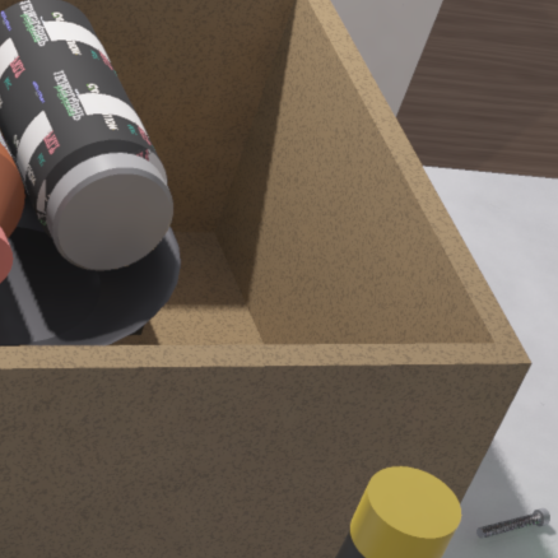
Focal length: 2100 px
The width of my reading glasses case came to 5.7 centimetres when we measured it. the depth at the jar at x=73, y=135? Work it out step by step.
Real span ≈ 6.0 cm
Opposite edges: (14, 163), (130, 104)
Span in the image = sqrt((130 - 14)^2 + (163 - 104)^2) = 130 px
Depth = focal length * real span / span in the image = 2100 * 6.0 / 130 = 96.9 cm
